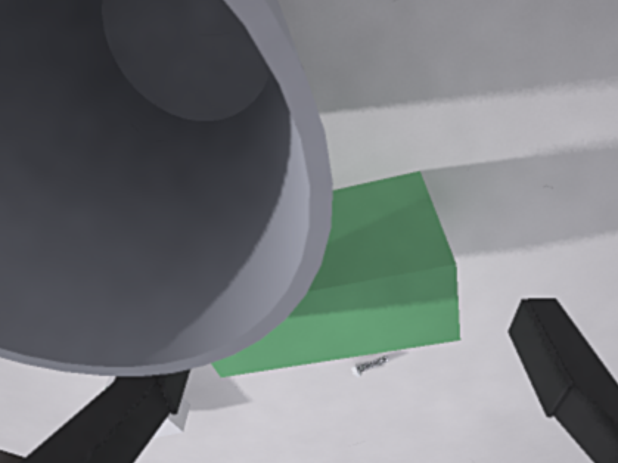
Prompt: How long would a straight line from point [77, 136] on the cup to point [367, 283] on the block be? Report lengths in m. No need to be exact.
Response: Just about 0.09m.

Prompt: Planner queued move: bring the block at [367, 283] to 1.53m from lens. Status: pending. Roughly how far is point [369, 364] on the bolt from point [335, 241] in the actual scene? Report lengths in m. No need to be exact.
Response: Approximately 0.11m.

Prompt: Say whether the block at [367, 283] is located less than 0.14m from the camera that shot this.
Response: Yes.

